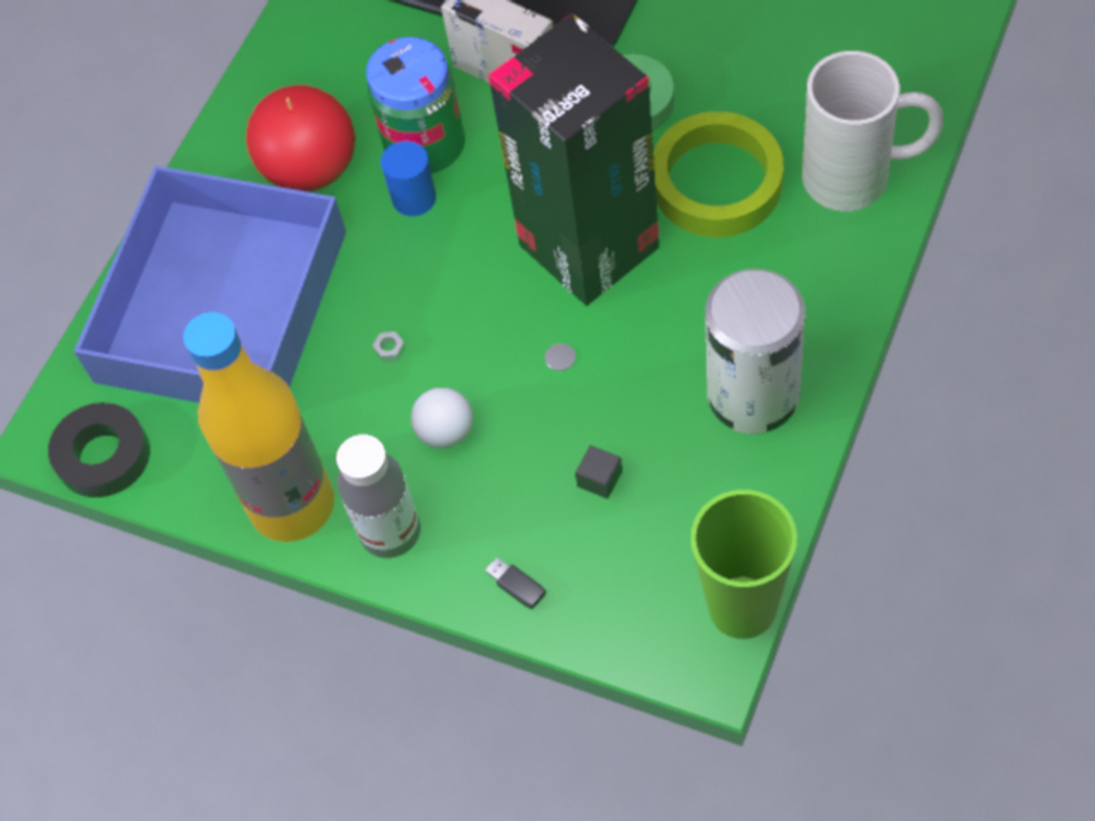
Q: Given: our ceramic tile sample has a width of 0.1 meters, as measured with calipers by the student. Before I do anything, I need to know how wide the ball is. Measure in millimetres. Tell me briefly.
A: About 41mm across.
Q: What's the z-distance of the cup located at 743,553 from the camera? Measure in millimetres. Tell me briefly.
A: Estimated at 1231mm.
